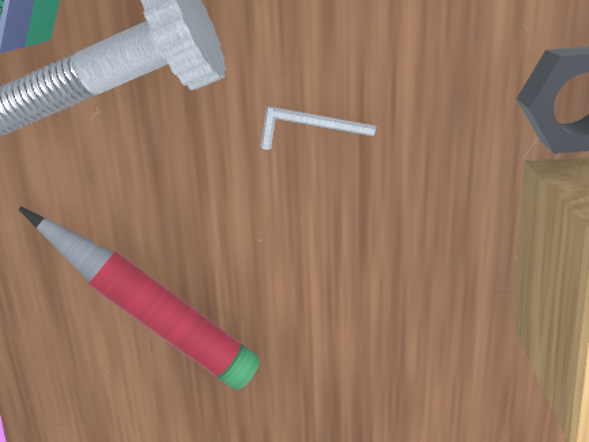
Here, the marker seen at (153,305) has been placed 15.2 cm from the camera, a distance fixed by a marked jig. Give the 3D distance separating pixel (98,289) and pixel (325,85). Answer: 7.2 cm
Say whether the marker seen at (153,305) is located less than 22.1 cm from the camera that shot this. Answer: Yes
